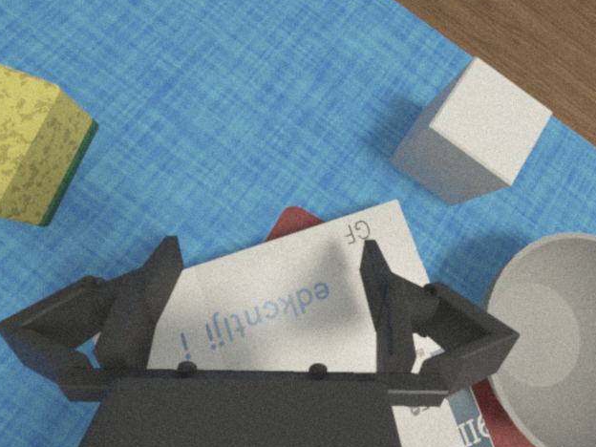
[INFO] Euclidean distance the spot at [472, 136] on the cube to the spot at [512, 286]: 10 centimeters
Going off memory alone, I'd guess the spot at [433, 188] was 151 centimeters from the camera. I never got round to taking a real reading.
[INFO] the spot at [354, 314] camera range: 15 centimeters
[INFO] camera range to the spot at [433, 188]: 19 centimeters
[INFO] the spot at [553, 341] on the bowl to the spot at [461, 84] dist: 15 centimeters
